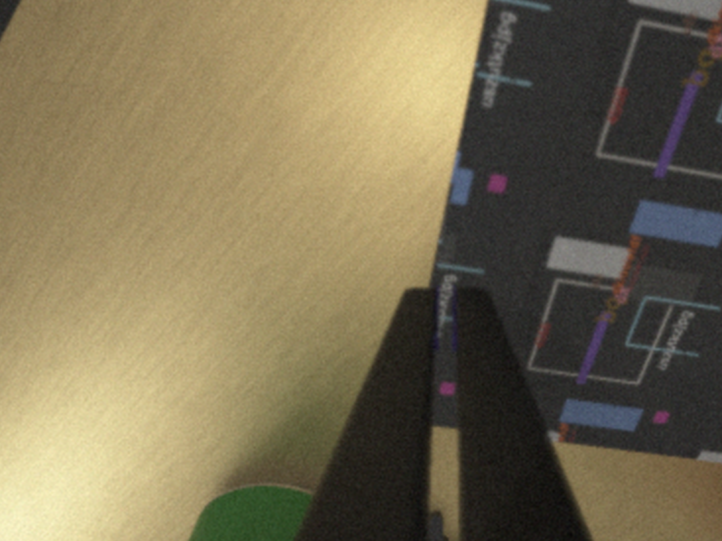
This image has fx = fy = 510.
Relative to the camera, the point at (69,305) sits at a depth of 6.4 in.
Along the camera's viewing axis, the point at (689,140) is 3.8 in out.
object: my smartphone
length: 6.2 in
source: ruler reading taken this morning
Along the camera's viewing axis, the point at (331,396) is 6.6 in out.
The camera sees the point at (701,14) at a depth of 3.3 in.
